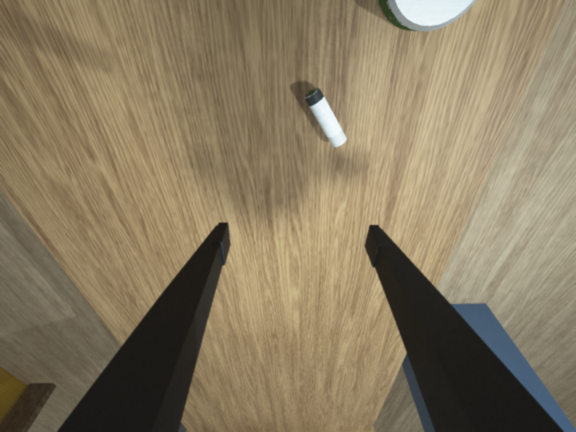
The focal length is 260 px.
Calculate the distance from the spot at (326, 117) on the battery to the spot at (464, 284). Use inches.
67.9 inches
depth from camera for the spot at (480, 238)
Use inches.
53.8 inches
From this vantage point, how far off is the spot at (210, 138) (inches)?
12.5 inches
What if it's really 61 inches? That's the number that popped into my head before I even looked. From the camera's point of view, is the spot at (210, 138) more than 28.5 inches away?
Nope
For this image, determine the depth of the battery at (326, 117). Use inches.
11.3 inches
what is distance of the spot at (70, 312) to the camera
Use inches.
68.4 inches
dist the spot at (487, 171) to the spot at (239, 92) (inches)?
12.9 inches
